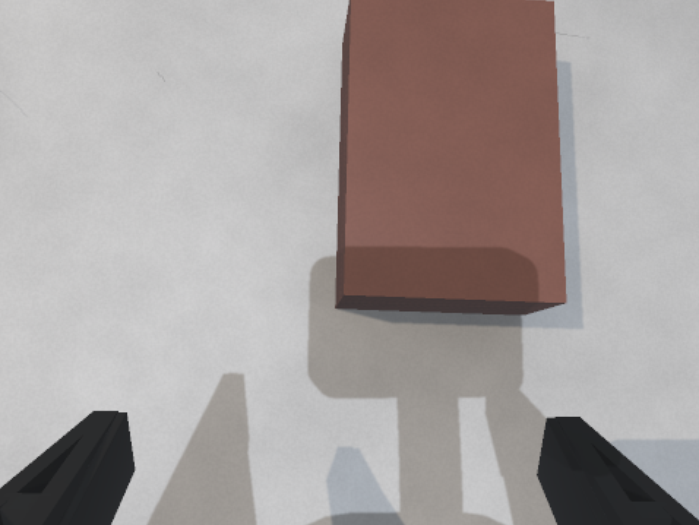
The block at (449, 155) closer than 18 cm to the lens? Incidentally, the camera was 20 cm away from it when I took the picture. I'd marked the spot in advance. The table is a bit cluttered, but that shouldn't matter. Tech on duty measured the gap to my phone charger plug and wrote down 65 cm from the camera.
no
